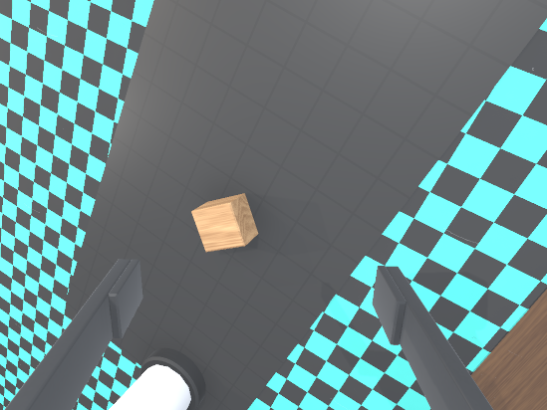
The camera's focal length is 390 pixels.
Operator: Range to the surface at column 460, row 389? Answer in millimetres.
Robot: 71 millimetres
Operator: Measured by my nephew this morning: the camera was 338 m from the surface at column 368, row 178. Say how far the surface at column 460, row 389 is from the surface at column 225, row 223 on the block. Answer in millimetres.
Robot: 306 millimetres
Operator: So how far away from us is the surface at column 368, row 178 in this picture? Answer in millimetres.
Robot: About 338 millimetres, going by the photo. Is 338 m a typo?
